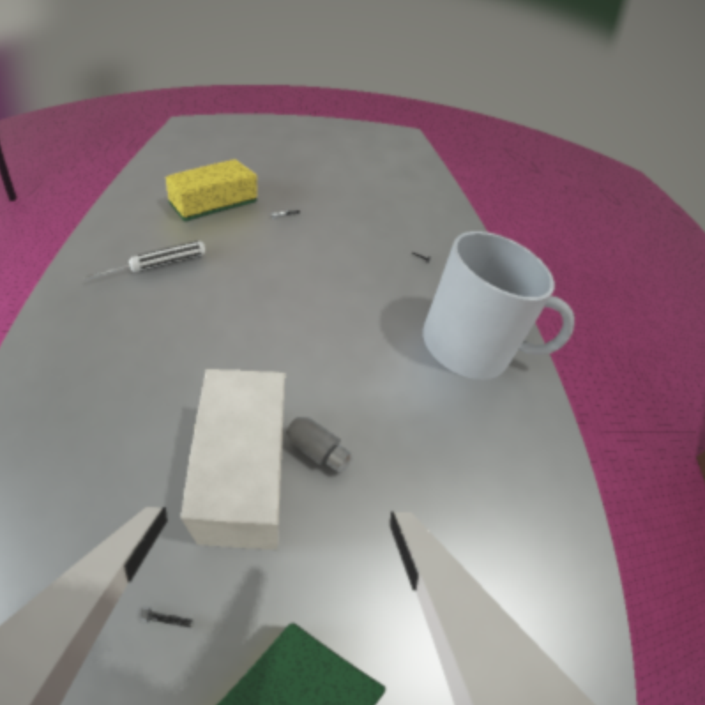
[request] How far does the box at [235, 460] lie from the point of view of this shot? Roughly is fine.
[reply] 21 cm
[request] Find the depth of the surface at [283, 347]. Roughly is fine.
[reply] 34 cm
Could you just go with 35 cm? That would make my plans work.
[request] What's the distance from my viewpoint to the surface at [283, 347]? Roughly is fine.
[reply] 34 cm
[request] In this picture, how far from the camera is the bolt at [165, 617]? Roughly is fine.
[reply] 18 cm
